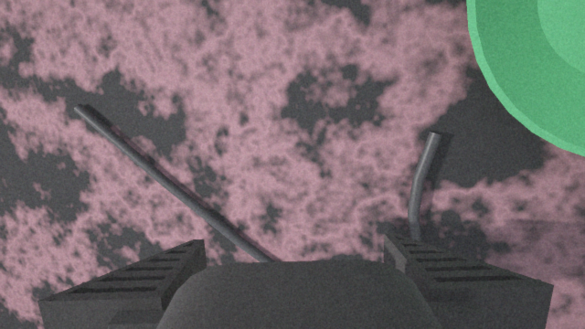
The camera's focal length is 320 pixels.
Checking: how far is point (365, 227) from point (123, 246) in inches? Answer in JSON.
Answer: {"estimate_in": 6.7}
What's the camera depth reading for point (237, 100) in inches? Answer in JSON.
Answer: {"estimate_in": 7.1}
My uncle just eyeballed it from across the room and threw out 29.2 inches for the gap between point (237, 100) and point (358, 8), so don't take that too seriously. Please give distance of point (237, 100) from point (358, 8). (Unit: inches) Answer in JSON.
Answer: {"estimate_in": 3.1}
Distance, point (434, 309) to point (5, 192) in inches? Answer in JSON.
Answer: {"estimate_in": 11.7}
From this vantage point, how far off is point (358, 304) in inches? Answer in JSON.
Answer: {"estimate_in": 2.5}
